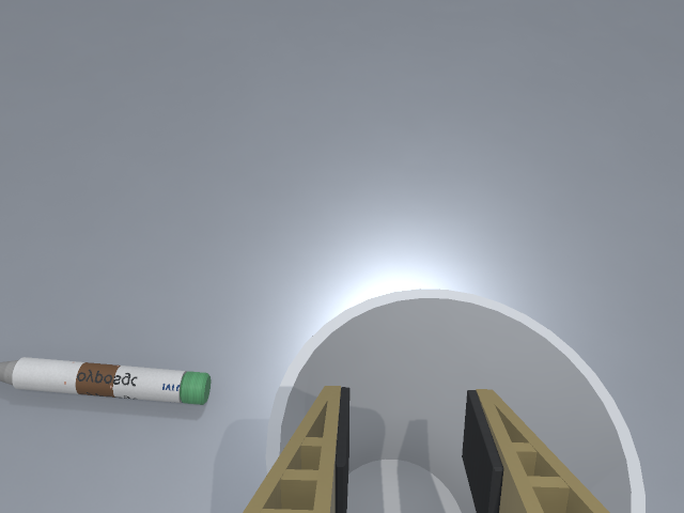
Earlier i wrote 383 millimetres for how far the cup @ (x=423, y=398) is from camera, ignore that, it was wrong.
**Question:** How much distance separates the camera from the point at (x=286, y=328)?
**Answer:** 253 millimetres

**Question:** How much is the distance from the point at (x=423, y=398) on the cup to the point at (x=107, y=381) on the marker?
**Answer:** 127 millimetres

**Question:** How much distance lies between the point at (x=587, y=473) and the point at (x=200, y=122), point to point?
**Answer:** 287 millimetres

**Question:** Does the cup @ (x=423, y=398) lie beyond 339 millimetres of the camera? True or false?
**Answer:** False

